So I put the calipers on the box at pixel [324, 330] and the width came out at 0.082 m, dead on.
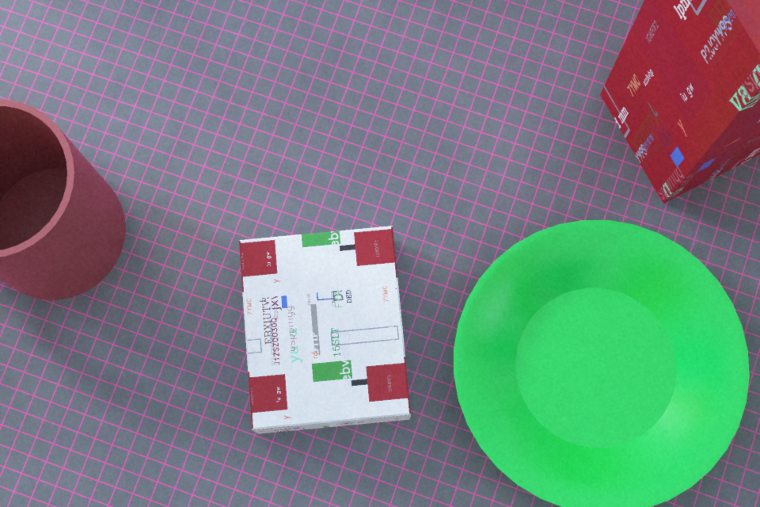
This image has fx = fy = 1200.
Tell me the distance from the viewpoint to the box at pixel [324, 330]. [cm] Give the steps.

Real size = 8.2 cm (given)
Edge pixels: (245, 337), (401, 322)
Size in pixels = sqrt((401 - 245)**2 + (337 - 322)**2) = 157 px
Depth = focal length * real size / size in pixels = 1200 * 8.2 / 157 = 62.7 cm
